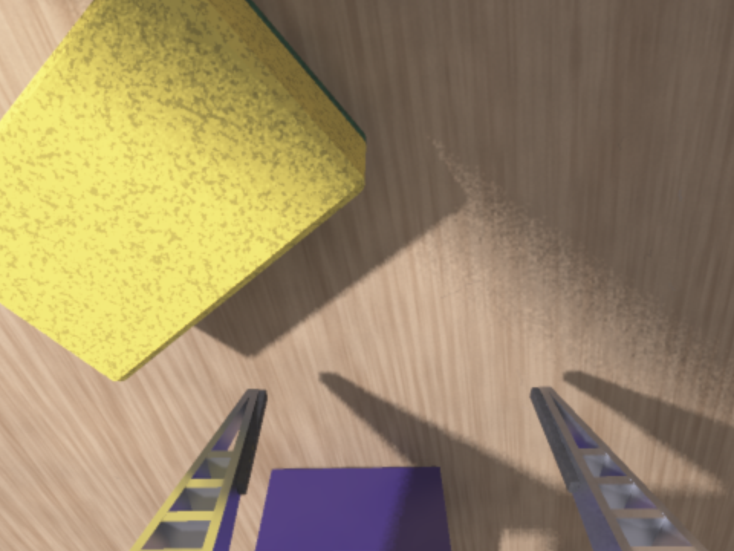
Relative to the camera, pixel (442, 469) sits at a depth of 202 mm.
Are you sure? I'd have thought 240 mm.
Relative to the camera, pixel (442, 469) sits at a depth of 202 mm.
